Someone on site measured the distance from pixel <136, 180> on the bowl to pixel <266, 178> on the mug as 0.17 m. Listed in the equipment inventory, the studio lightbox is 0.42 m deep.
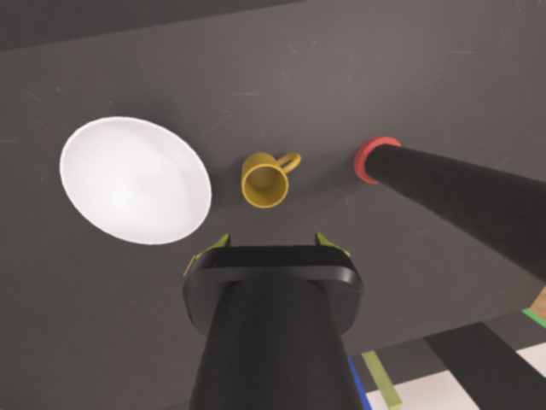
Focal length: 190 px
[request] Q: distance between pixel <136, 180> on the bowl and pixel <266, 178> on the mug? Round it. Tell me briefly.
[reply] The distance from pixel <136, 180> on the bowl to pixel <266, 178> on the mug is 0.17 m.
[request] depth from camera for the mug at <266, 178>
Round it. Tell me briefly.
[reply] In camera coordinates, the mug at <266, 178> has a depth of 0.27 m.
